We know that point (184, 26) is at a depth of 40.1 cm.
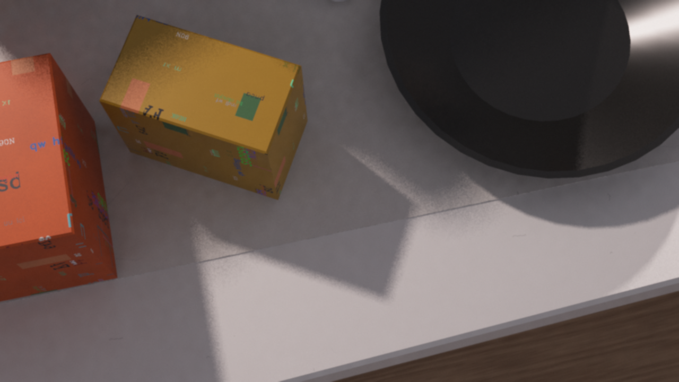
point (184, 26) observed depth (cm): 40.1
